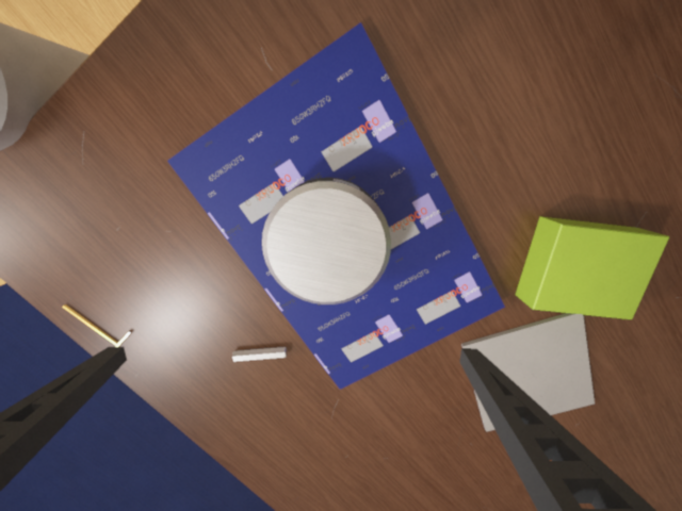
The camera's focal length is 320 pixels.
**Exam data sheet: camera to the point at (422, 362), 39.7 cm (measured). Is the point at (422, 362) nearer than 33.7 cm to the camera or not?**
no

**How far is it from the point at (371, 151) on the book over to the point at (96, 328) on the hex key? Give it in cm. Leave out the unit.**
37.1

